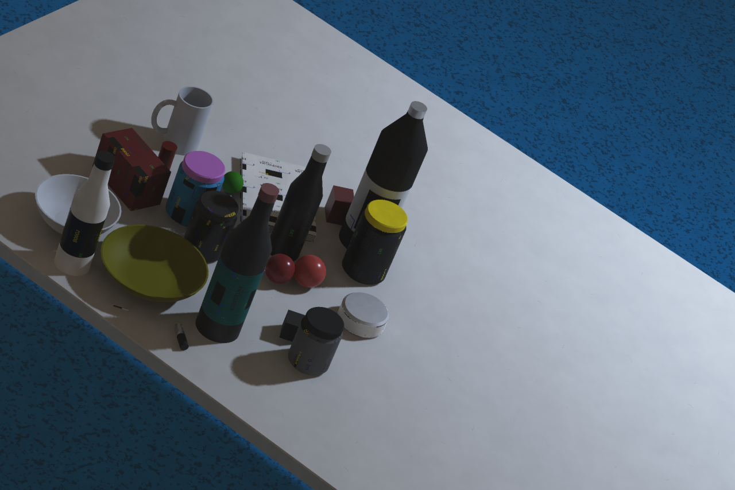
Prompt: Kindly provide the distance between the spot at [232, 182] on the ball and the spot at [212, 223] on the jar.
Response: 22cm

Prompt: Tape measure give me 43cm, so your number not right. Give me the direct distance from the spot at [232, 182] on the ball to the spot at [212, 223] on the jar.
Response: 43cm

